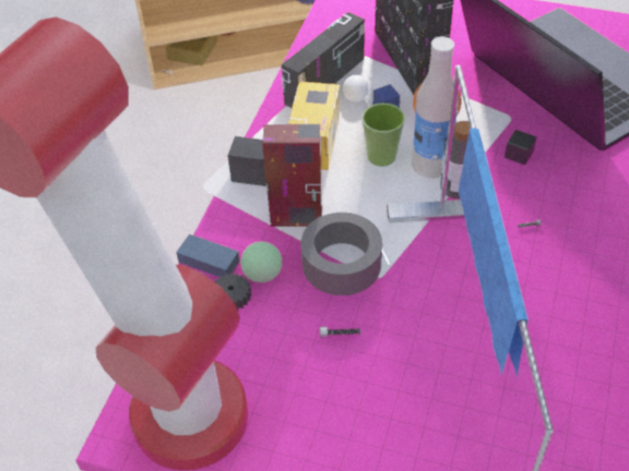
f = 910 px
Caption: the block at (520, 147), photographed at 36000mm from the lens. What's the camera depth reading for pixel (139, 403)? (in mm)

The depth is 1108mm.

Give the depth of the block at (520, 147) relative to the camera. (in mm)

36000mm can't be right. It looks like about 1382mm.

